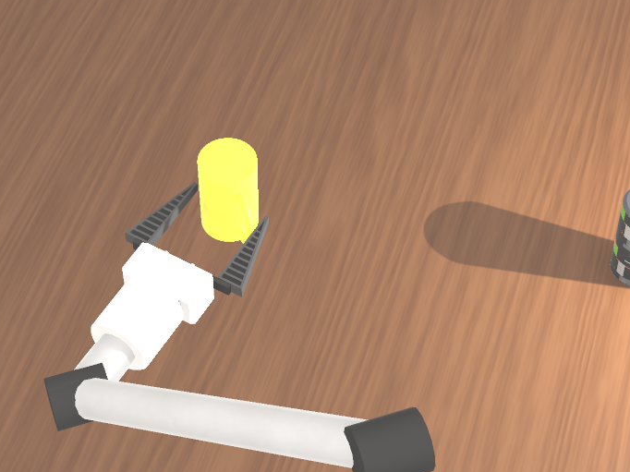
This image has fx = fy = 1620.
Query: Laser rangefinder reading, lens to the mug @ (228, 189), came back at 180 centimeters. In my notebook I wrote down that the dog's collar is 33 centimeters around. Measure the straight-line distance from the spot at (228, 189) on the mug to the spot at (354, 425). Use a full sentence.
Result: A straight line from the spot at (228, 189) on the mug to the spot at (354, 425) would be 48 centimeters long.
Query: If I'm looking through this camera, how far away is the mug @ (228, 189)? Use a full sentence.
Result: Relative to the camera, the mug @ (228, 189) sits at a depth of 180 centimeters.
